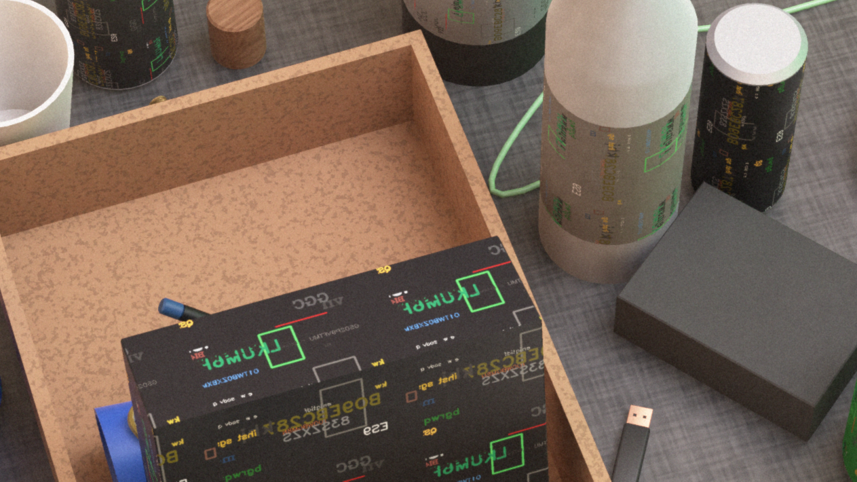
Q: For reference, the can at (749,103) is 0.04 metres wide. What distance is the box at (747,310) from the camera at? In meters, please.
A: 1.19 metres
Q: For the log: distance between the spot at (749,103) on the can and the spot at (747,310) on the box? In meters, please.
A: 0.08 metres
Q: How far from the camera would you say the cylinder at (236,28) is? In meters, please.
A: 1.27 metres
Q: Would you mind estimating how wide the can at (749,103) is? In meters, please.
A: 0.04 metres
